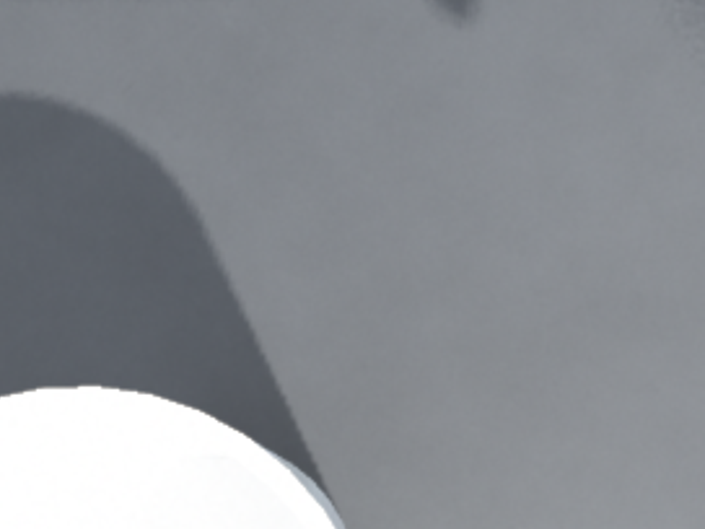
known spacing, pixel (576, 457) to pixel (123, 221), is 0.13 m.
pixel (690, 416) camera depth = 0.31 m
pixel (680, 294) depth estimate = 0.32 m
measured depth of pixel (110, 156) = 0.34 m
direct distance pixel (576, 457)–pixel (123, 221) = 0.13 m
